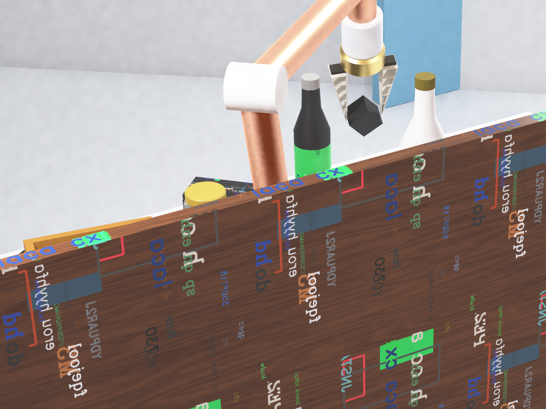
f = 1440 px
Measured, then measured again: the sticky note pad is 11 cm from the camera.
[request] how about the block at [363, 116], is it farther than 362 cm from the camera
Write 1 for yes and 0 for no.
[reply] 0
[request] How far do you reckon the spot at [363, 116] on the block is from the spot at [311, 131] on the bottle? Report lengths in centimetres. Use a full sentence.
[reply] Going straight from the spot at [363, 116] on the block to the spot at [311, 131] on the bottle covers 9 cm.
